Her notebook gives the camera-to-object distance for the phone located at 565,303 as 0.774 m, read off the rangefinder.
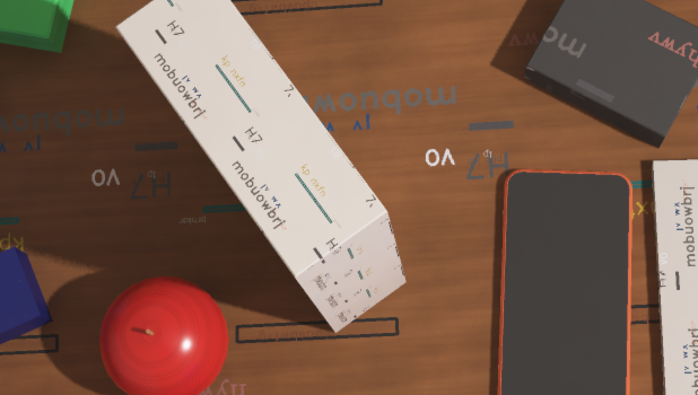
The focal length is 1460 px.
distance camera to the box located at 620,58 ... 0.781 m
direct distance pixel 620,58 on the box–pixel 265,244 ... 0.215 m
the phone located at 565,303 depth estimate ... 0.774 m
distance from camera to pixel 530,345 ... 0.771 m
